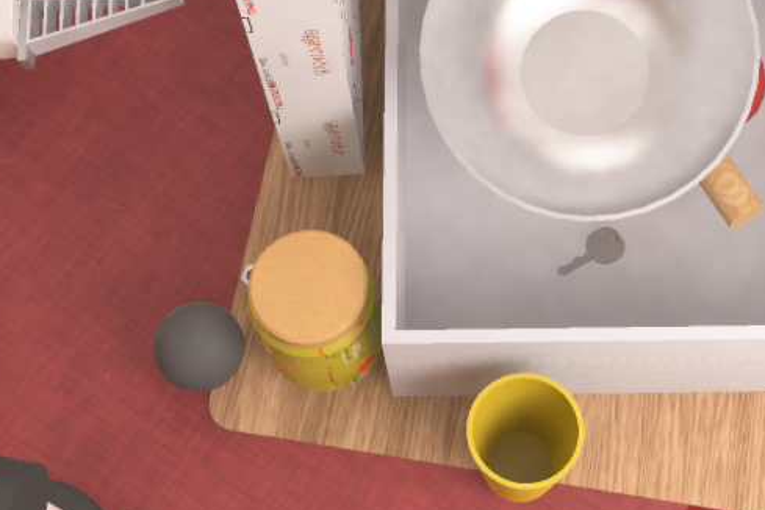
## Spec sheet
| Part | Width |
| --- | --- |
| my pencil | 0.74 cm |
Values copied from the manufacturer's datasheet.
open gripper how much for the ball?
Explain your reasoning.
Distance from the camera ≈ 83.5 cm
Opposite edges: (154, 347), (244, 347)
Apparent size = 244 - 154 = 90 px
Focal length ≈ 1350 px
Actual size = distance from the camera · apparent size / focal length = 83.5 · 90 / 1350 = 5.6 cm
